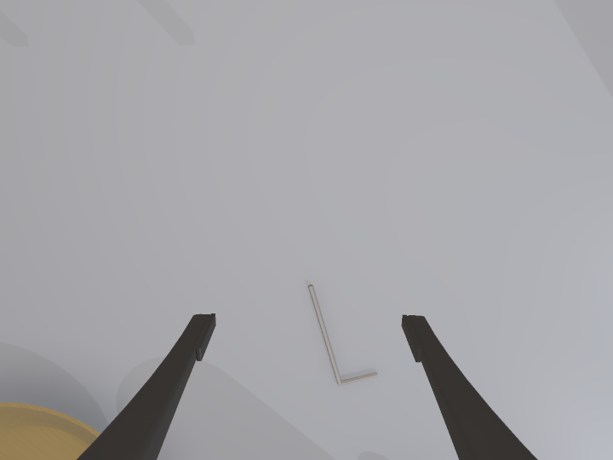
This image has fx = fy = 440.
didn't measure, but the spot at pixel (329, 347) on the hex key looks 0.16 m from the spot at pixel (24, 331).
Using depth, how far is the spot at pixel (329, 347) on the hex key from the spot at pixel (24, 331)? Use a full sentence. The direct distance between the spot at pixel (329, 347) on the hex key and the spot at pixel (24, 331) works out to 0.18 m.
